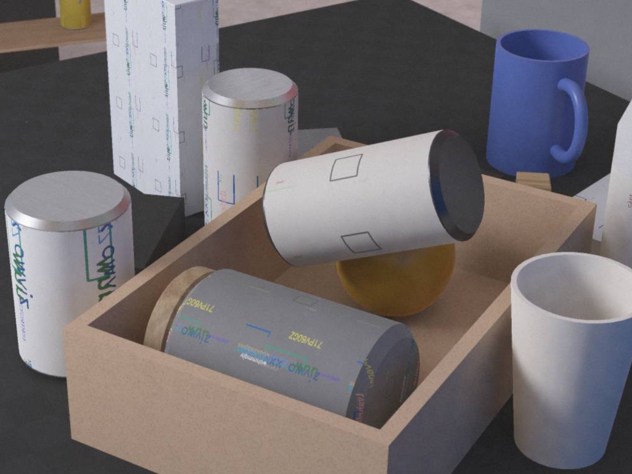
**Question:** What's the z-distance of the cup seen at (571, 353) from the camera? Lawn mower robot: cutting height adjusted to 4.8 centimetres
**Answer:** About 71.2 centimetres.

